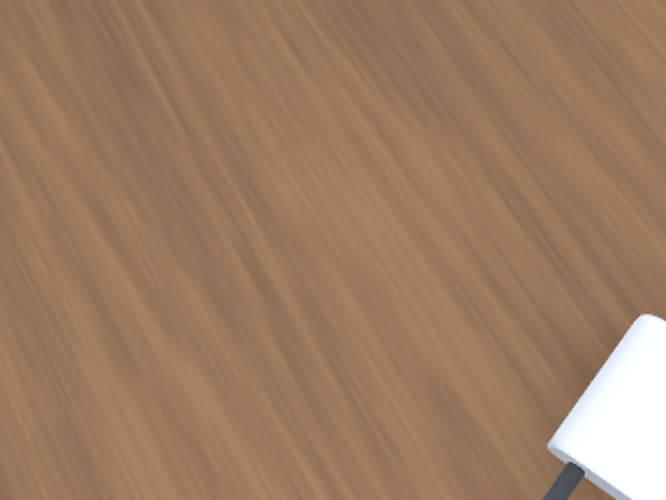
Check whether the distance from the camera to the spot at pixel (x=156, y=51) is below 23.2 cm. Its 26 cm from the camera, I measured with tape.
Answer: Nope
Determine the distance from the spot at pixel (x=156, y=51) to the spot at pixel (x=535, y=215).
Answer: Roughly 11.5 cm
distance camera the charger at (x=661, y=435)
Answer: Roughly 20.4 cm
